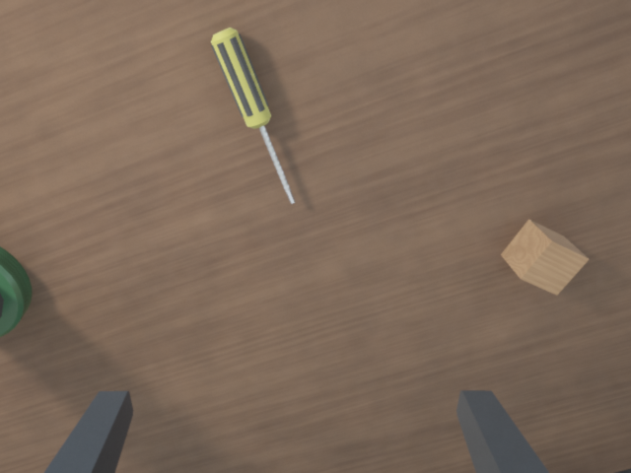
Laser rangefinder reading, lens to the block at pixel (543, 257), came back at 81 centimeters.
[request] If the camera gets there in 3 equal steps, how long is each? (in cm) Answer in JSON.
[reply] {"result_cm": 27}
